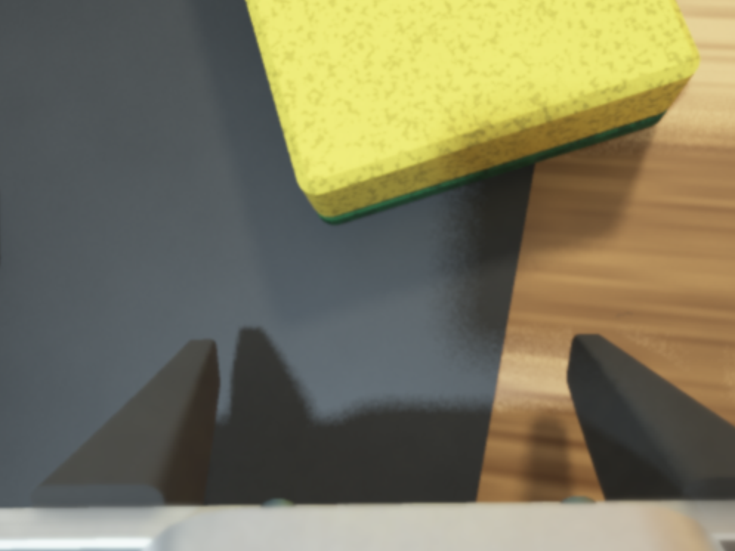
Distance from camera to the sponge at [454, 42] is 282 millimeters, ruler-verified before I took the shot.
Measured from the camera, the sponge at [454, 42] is 282 millimeters away.
